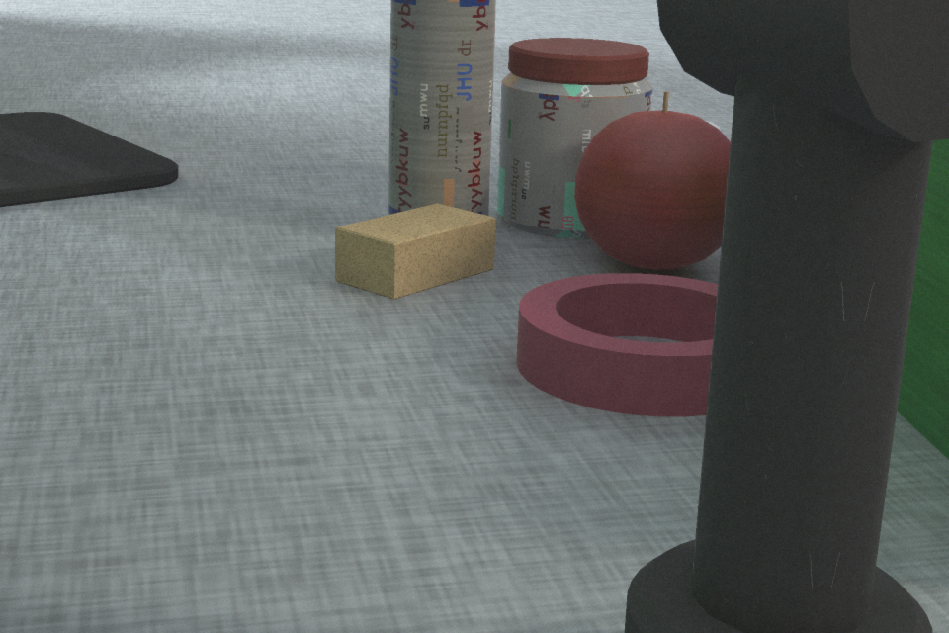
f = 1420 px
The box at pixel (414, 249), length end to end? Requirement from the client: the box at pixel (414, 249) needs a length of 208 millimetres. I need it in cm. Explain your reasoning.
Depth ≈ 68.1 cm
Edges: (335, 270), (494, 232)
Size in pixels = √((494 - 335)² + (270 - 232)²) = 163 px
Actual size = depth × size in pixels / focal length = 68.1 × 163 / 1420 = 7.8 cm
